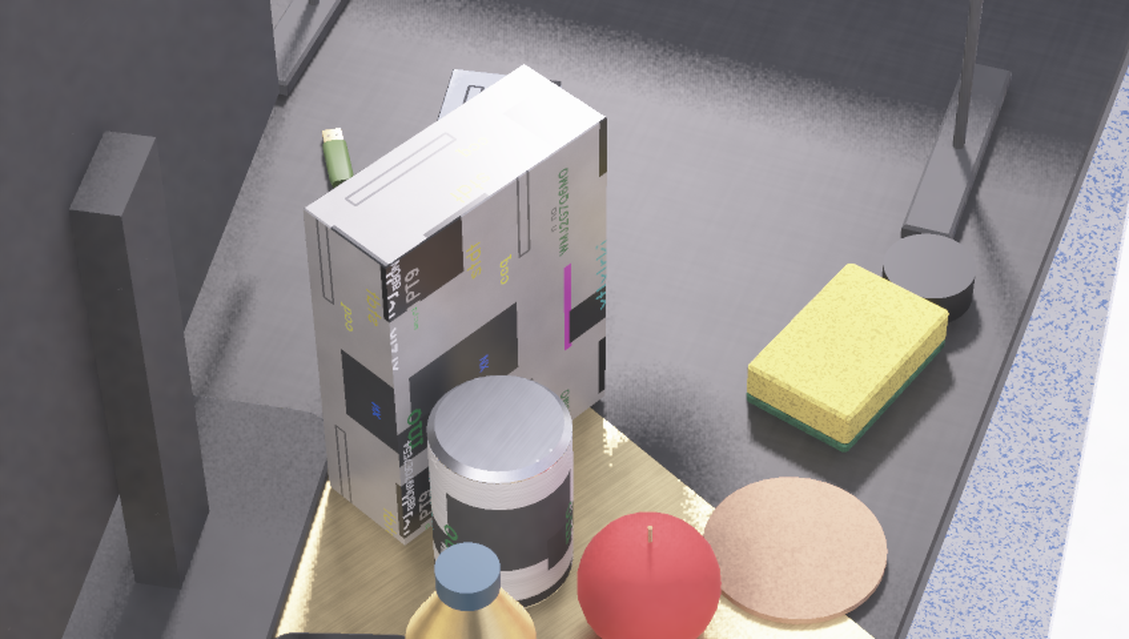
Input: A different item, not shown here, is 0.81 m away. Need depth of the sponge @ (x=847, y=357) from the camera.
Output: Around 1.6 m
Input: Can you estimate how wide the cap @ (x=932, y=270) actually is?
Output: Around 0.06 m
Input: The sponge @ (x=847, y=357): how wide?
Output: Around 0.07 m
